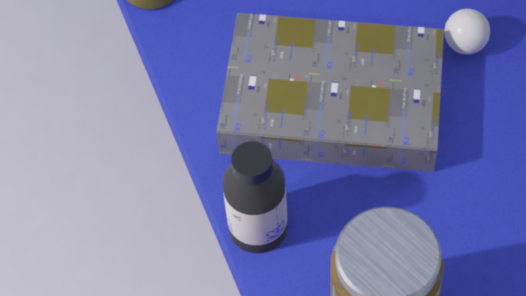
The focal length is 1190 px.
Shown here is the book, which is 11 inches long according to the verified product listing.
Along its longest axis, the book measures 11 inches.
